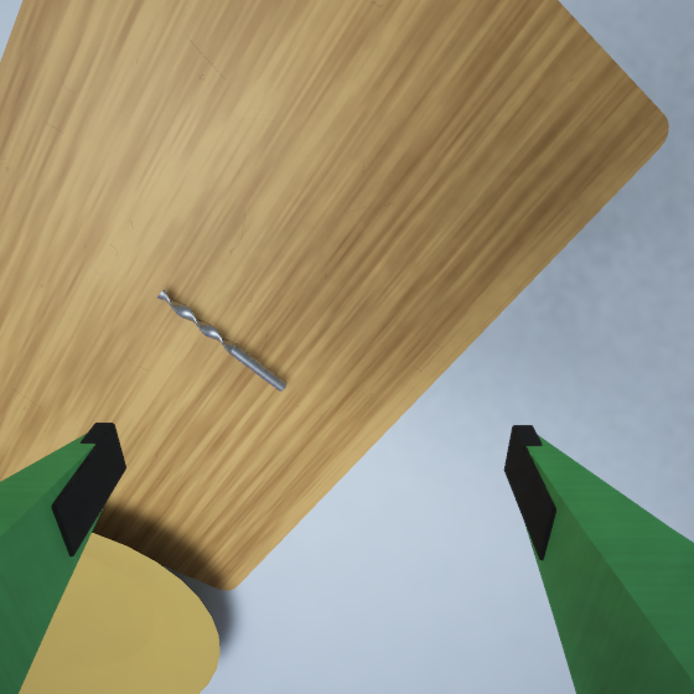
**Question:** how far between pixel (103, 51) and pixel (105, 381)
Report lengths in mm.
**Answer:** 136 mm

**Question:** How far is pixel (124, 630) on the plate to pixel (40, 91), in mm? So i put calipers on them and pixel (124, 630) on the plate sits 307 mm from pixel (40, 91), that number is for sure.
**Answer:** 307 mm

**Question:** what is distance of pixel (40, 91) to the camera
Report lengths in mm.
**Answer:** 174 mm

